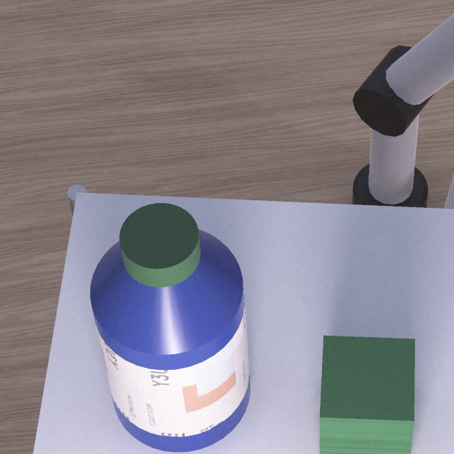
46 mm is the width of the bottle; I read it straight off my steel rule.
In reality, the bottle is 46 mm wide.
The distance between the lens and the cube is 518 mm.
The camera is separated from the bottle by 483 mm.
